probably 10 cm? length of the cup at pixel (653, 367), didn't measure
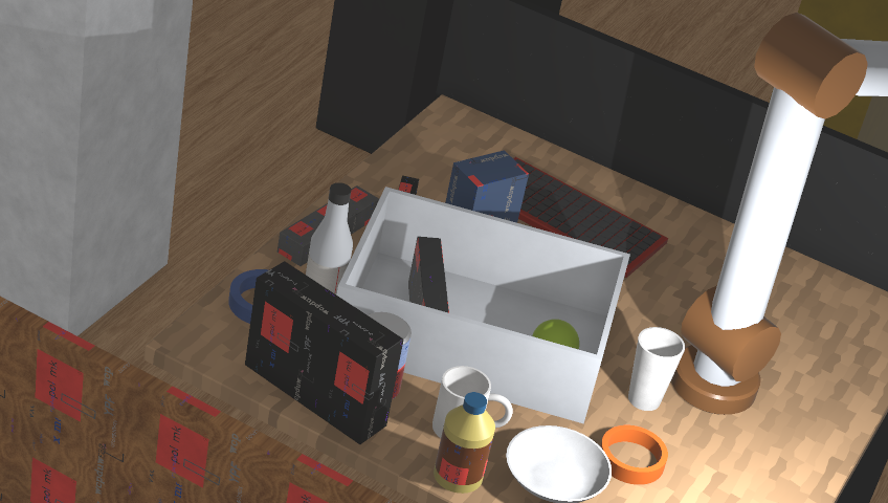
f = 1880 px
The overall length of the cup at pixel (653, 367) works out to 12 cm.
